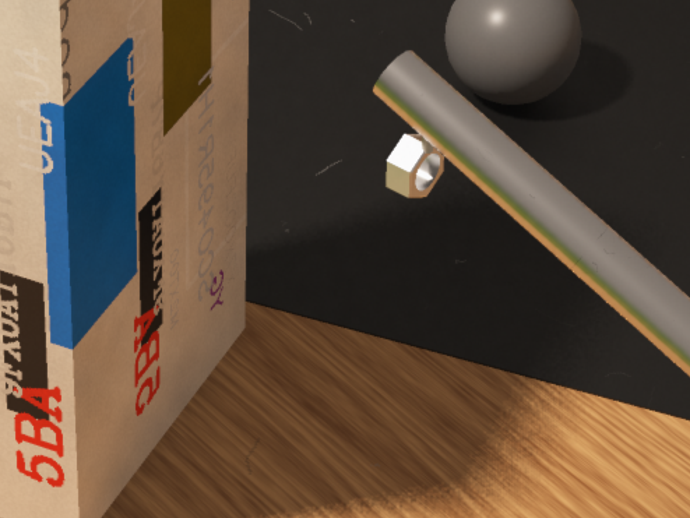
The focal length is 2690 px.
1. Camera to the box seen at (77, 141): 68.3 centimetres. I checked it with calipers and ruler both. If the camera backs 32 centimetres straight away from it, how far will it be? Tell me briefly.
It works out to 100.3 centimetres.
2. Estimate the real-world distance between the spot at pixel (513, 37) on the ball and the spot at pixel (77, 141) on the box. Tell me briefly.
It comes to 26.1 centimetres.
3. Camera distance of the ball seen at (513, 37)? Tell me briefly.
The camera is 90.8 centimetres from the ball seen at (513, 37).
